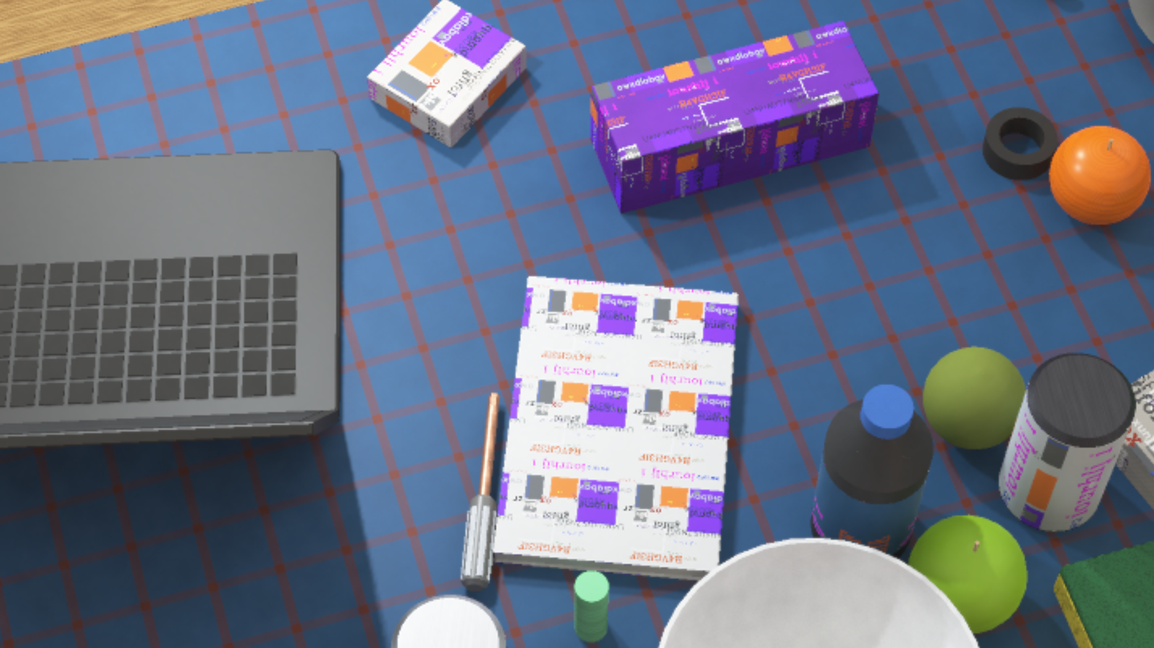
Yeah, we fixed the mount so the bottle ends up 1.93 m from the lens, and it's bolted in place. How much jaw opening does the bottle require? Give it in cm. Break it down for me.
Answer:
Depth = 193.0 cm, as given
Edge pixels: (823, 453), (925, 479)
Apparent size = sqrt((925 - 823)**2 + (479 - 453)**2) = 105 px
Focal length ~ 2380 px
Real size = depth * apparent size / focal length = 193.0 * 105 / 2380 = 8.5 cm
